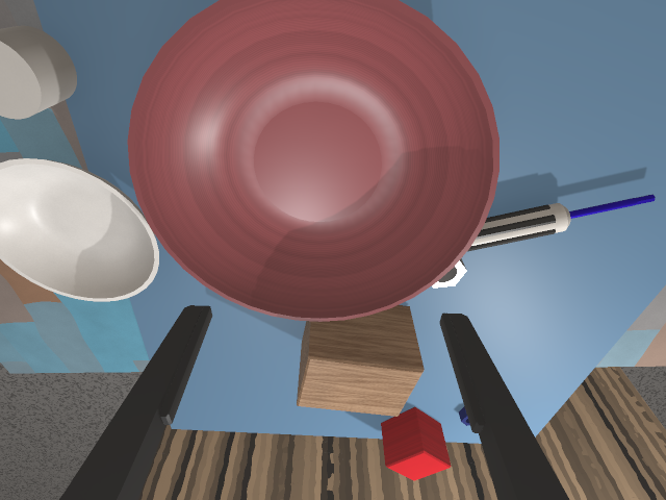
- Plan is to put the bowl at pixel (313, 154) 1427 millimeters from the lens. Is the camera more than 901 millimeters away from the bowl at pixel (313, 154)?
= no
